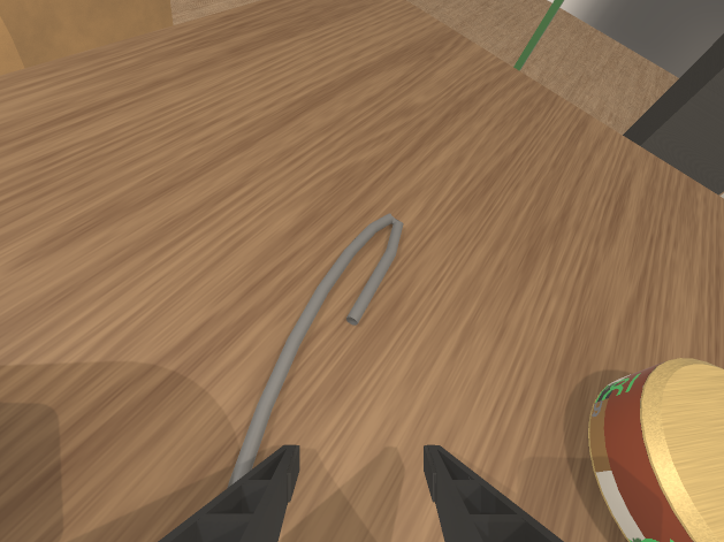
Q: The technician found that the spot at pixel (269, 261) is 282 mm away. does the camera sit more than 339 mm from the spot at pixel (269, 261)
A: nope
